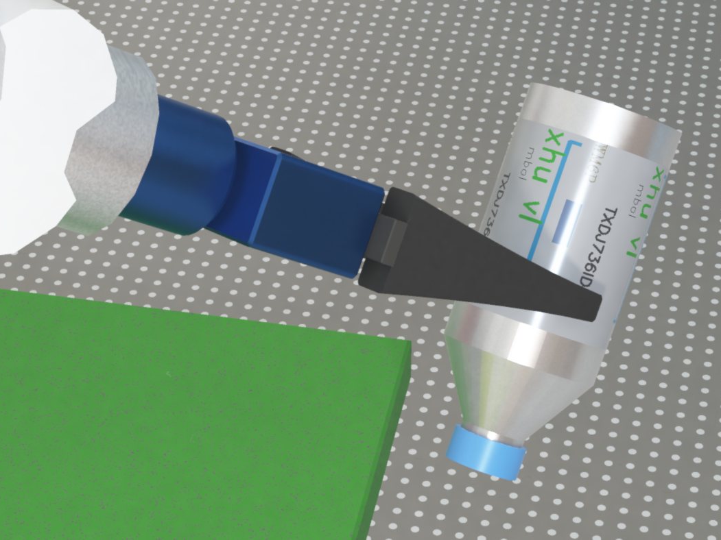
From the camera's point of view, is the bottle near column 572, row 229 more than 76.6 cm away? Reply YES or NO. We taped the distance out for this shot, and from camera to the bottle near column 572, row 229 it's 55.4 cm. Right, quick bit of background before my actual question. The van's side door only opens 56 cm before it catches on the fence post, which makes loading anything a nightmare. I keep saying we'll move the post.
NO

